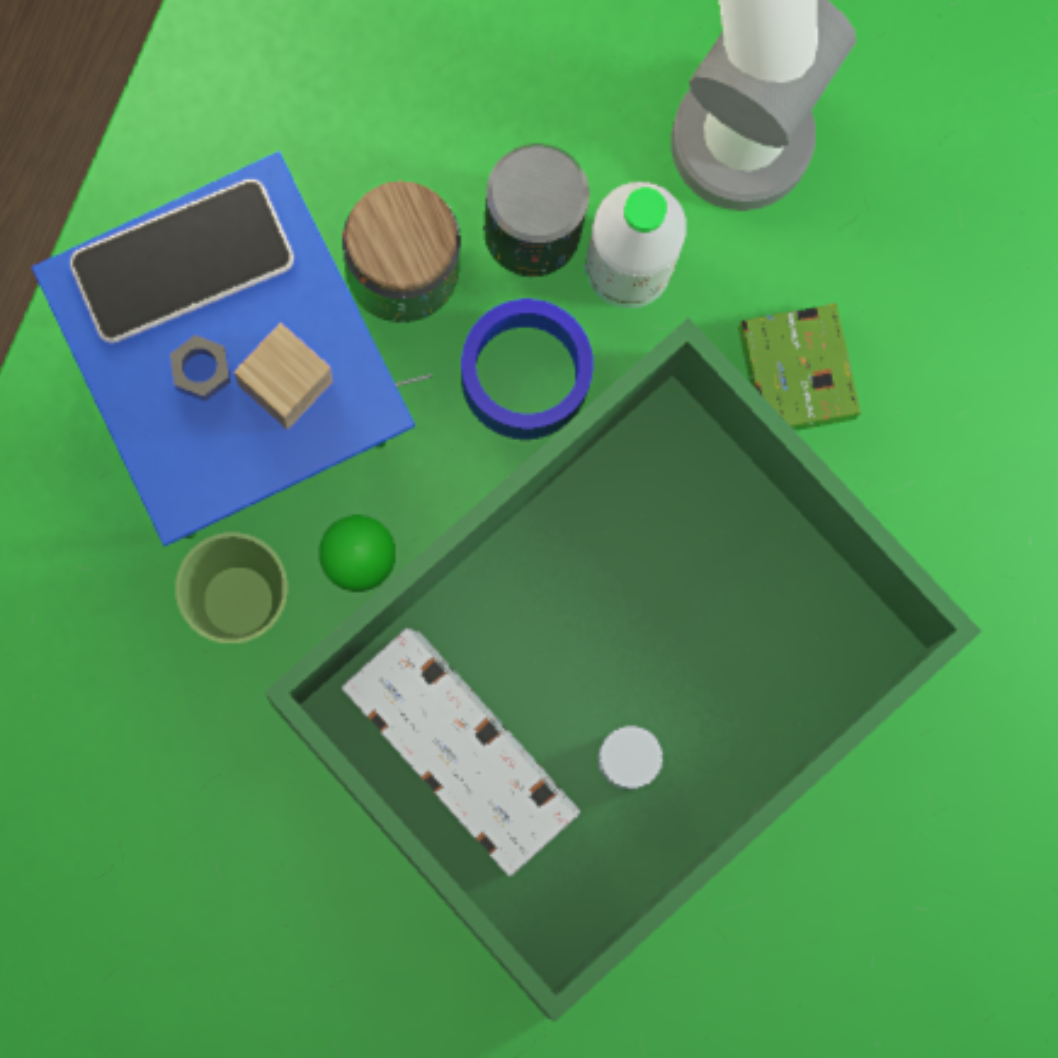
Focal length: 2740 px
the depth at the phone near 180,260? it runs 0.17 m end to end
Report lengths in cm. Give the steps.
Real span ≈ 17.0 cm (as stated)
Edges: (85, 301), (277, 220)
Span in the image = sqrt((277 - 85)^2 + (301 - 220)^2) = 208 px
Depth = focal length * real span / span in the image = 2740 * 17.0 / 208 = 223.9 cm
